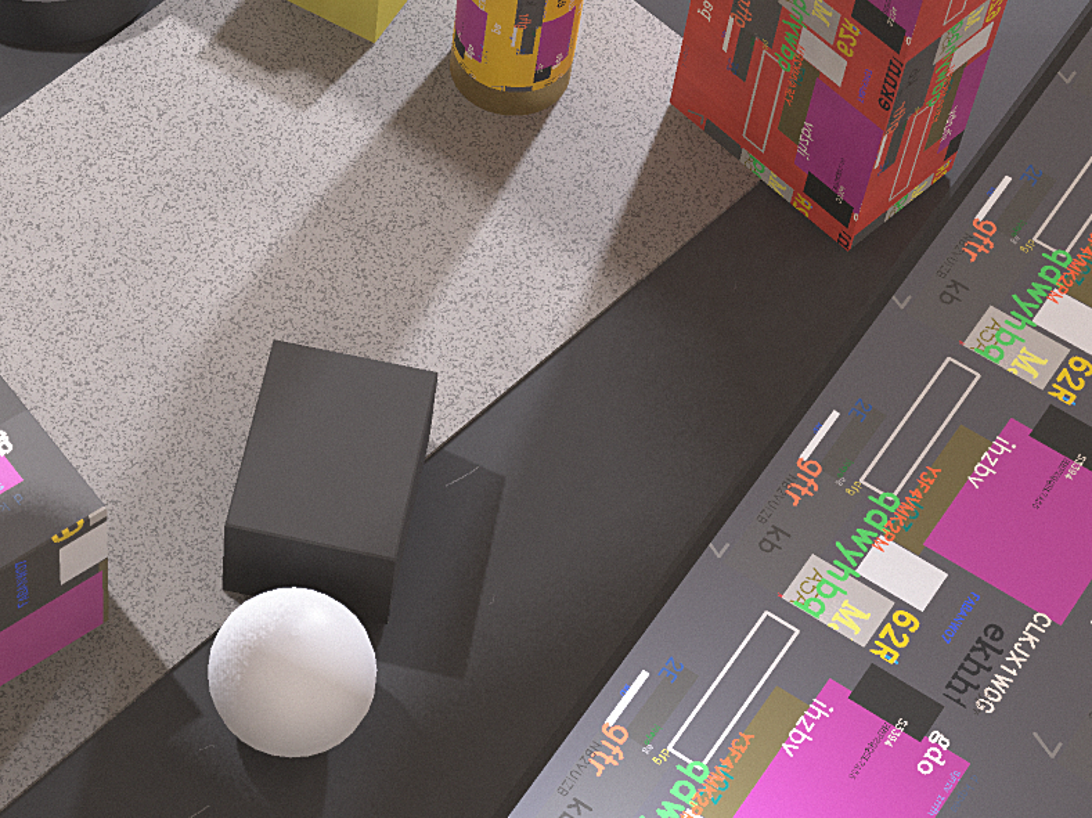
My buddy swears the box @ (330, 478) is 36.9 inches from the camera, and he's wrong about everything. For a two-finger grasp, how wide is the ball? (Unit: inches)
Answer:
~2.2 inches
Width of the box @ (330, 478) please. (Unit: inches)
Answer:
~2.4 inches
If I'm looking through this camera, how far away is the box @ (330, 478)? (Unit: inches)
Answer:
~45.6 inches
